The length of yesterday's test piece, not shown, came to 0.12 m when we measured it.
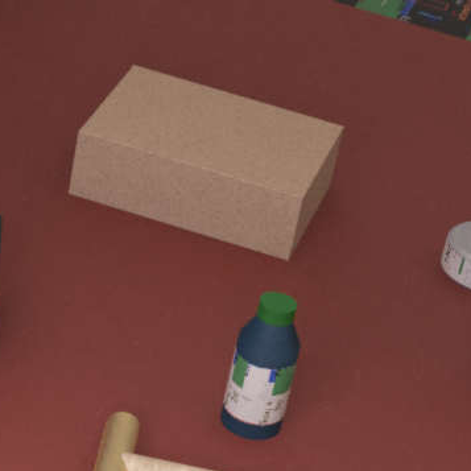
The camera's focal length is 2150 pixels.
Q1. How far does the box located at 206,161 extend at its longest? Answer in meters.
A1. I'd say 0.24 m.

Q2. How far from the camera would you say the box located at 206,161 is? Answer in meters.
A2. Estimated at 1.96 m.

